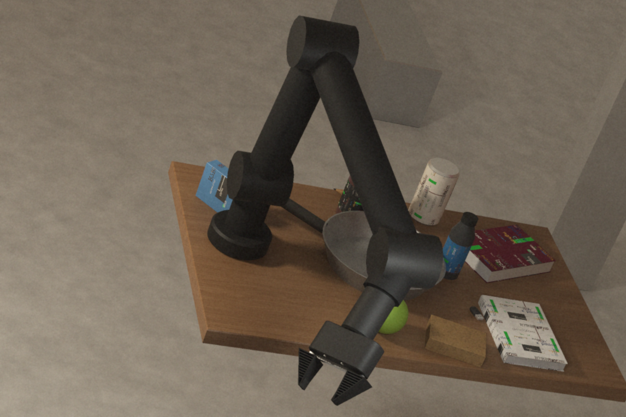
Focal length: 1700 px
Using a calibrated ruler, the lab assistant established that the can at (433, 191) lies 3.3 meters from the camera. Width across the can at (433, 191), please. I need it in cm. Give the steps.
Depth = 330.0 cm (from the question)
Edges: (418, 185), (449, 198)
Span in the image = sqrt((449 - 418)^2 + (198 - 185)^2) = 34 px
Actual span = depth * span in the image / focal length = 330.0 * 34 / 1700 = 6.6 cm
